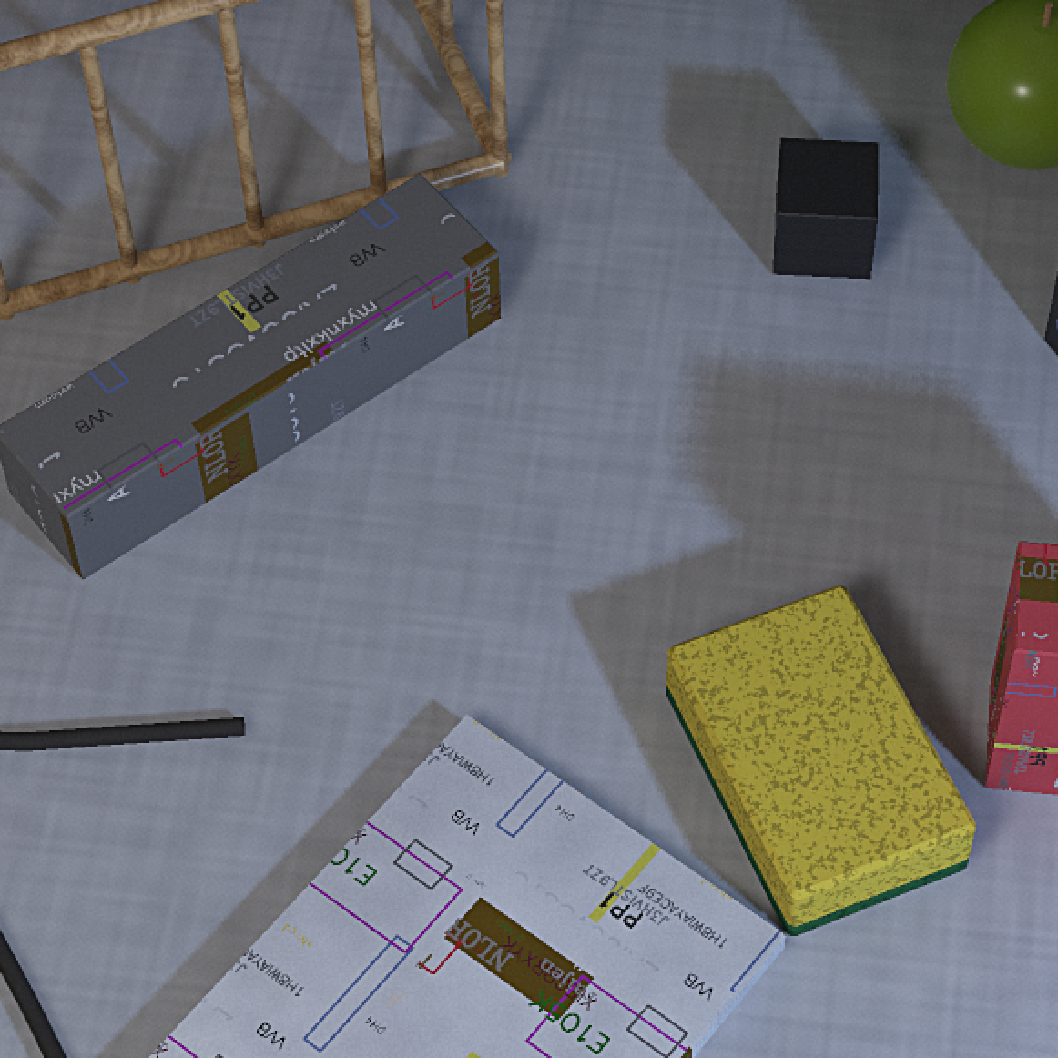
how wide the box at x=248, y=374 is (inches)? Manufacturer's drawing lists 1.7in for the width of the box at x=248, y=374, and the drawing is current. 1.7in
